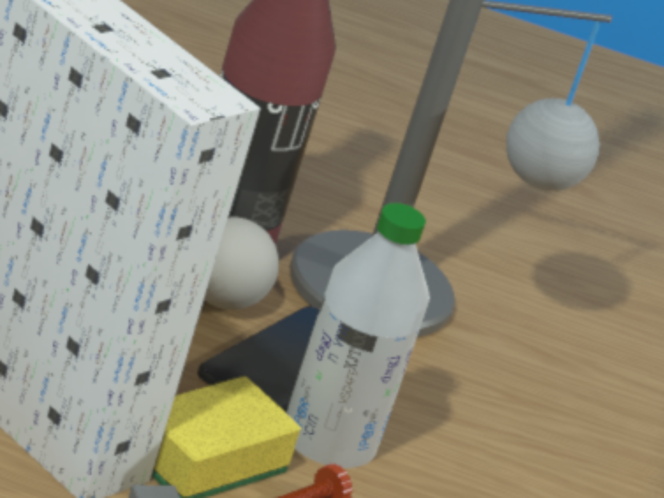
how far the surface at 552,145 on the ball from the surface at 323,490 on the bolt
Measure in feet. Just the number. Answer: 1
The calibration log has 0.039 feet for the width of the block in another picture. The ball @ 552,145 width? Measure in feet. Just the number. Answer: 0.2
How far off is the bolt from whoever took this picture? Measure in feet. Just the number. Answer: 6.1
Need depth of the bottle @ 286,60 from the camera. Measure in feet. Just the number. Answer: 6.6
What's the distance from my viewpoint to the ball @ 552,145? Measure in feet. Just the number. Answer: 6.6
